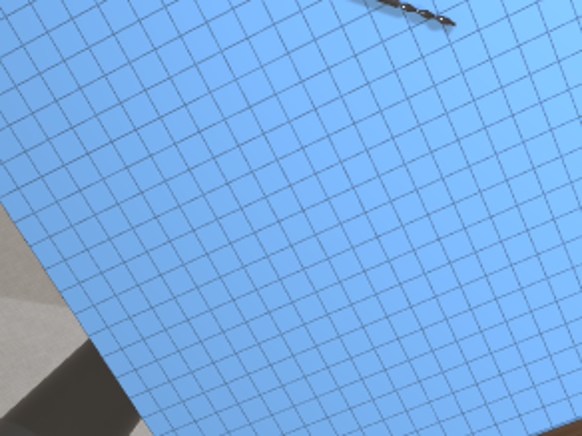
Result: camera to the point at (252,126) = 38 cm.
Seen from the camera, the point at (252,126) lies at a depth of 38 cm.
